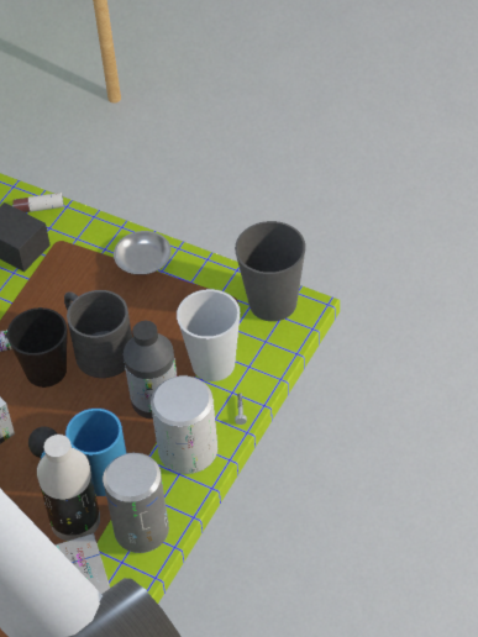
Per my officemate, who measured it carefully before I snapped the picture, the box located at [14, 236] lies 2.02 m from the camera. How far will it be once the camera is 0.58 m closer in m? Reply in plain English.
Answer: It works out to 1.44 m.
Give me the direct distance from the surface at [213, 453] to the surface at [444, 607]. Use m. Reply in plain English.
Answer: Straight line: 0.71 m.
